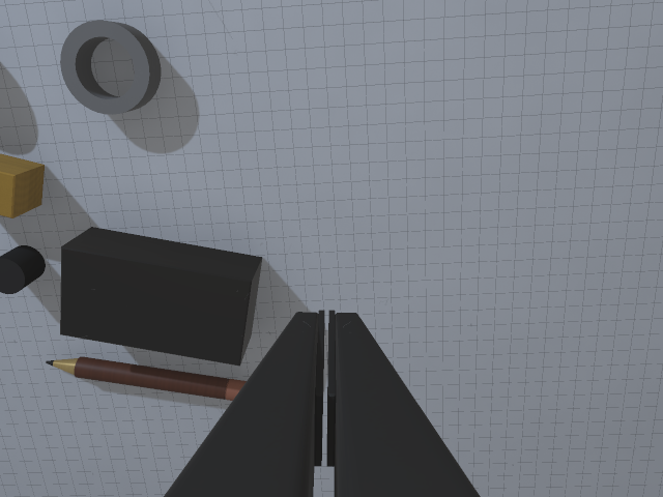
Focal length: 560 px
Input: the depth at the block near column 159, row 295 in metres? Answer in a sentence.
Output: That's 0.318 metres.
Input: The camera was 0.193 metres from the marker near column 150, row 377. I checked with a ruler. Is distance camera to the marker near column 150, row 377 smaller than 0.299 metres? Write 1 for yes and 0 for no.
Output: 1
